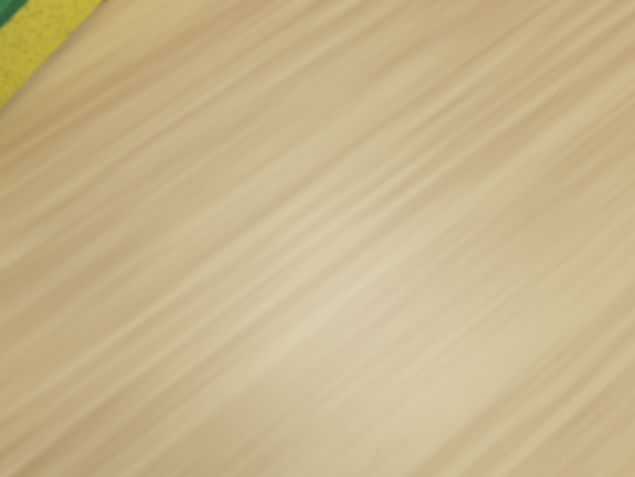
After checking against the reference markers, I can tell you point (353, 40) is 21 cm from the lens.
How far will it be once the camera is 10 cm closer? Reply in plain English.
Going by the figure you gave, it's 11 cm.
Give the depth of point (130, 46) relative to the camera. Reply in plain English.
The distance from the camera to point (130, 46) is 20.8 cm.
